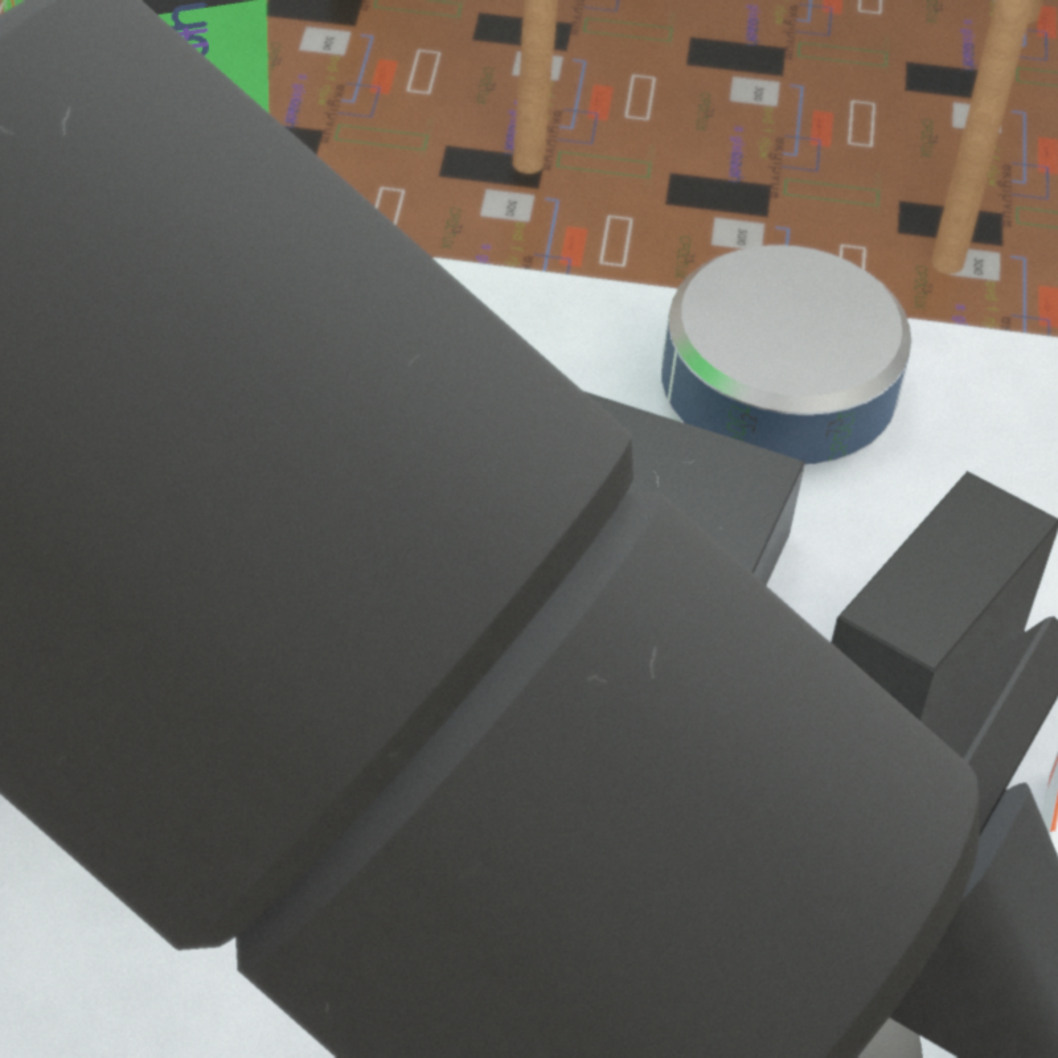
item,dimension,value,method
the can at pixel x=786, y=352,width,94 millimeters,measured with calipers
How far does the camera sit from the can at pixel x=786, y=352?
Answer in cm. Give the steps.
Actual size = 9.4 cm (as stated)
Edge pixels: (671, 307), (901, 389)
Size in pixels = sqrt((901 - 671)^2 + (389 - 307)^2) = 244 px
Focal length: about 2430 px
Depth = focal length * actual size / size in pixels = 2430 * 9.4 / 244 = 93.6 cm
